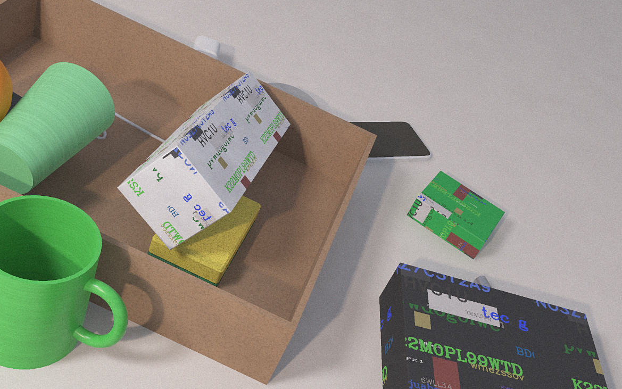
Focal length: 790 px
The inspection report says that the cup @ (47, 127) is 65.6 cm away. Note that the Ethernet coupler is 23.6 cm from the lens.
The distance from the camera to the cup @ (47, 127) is 65.6 cm.
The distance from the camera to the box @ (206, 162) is 64.8 cm.
